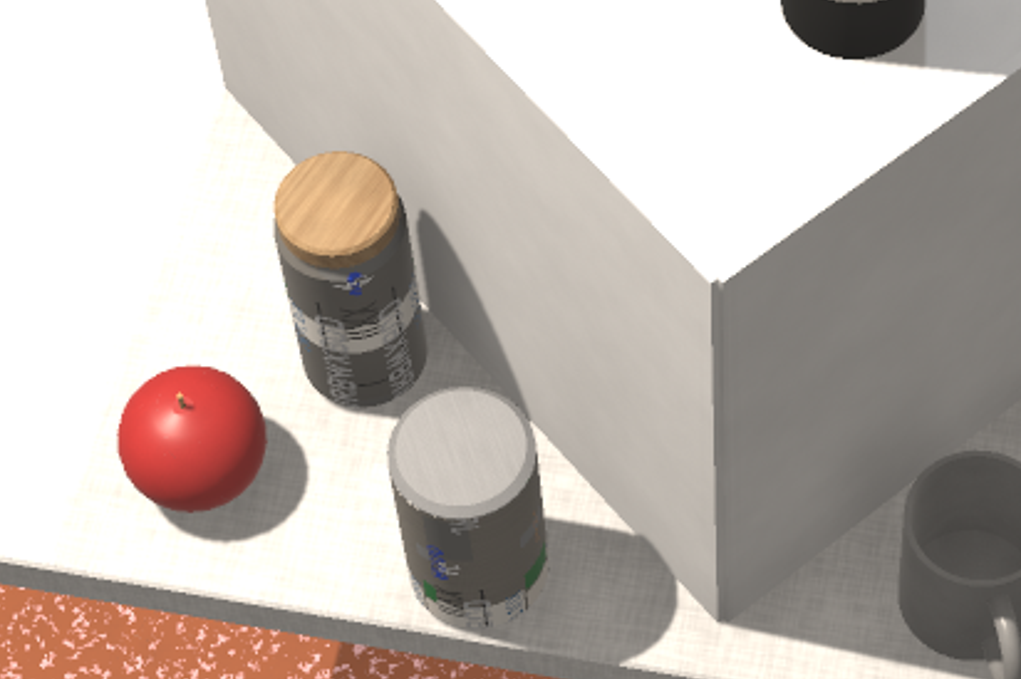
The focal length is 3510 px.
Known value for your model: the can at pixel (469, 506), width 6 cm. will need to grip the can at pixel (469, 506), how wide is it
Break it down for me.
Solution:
Real size = 6.0 cm (your figure)
There's nothing to calculate: the width is 6.0 cm.
